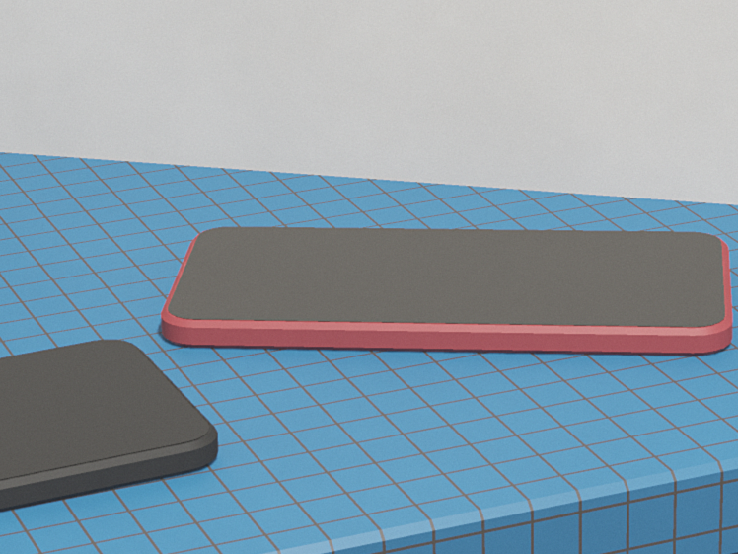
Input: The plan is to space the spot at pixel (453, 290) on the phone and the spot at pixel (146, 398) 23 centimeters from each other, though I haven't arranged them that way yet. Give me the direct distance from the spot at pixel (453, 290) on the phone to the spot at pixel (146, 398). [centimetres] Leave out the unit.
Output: 10.6
